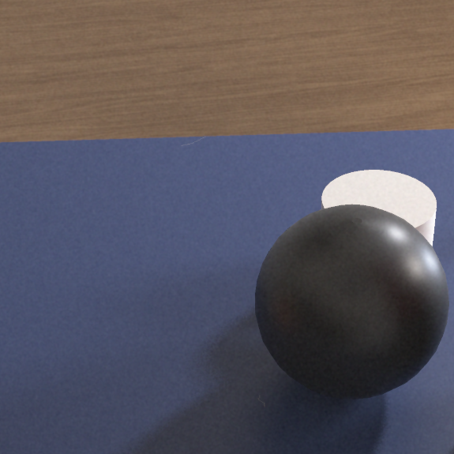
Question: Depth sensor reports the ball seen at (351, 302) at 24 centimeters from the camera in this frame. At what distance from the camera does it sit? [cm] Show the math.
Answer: Distance = 24.0 cm, as given
No estimate is needed, so the answer is 24.0 cm.
